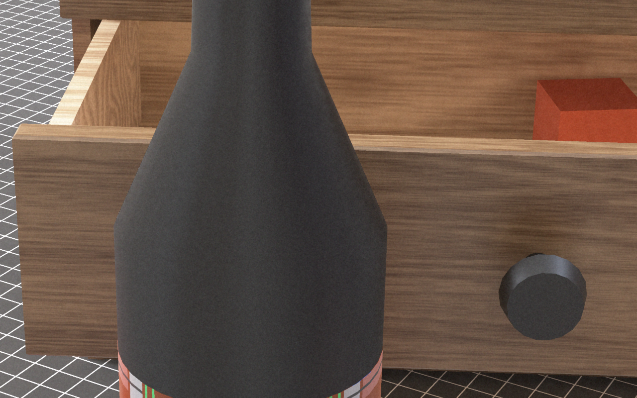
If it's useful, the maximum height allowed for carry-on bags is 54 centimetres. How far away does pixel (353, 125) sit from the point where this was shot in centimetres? 72.7cm
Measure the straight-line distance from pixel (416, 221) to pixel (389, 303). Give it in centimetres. 3.1cm
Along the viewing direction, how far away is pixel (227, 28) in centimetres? 39.6cm
